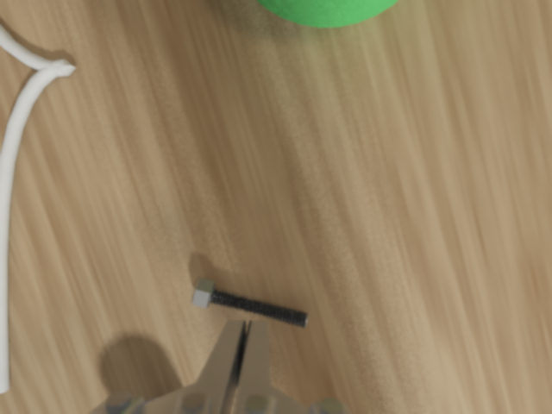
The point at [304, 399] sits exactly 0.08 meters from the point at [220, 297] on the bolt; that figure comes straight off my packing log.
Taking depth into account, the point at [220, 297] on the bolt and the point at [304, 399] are 0.08 meters apart.
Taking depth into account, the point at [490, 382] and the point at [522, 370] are 0.02 meters apart.
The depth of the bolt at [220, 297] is 0.17 meters.
